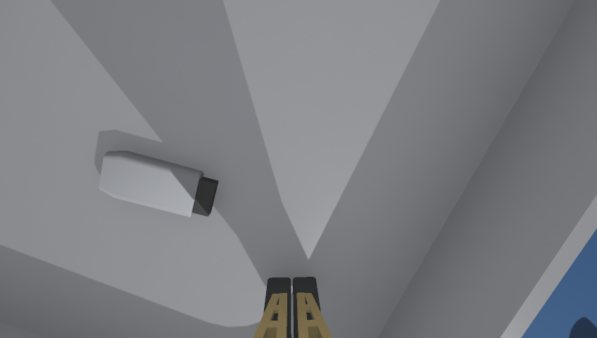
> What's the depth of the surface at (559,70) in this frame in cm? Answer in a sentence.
It's roughly 11 centimetres from the lens.
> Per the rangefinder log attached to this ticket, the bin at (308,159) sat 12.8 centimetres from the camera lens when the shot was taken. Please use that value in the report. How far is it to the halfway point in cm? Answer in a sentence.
That would be 6.4 centimetres.
